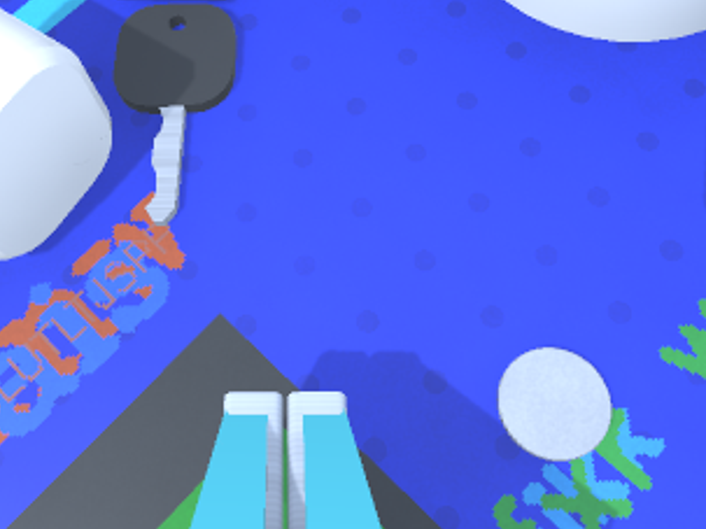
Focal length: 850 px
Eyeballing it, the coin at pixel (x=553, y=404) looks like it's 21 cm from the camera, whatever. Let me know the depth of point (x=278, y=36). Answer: 18 cm.
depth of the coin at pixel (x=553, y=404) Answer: 16 cm.
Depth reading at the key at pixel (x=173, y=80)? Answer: 18 cm.
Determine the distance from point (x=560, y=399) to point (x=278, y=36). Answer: 10 cm.
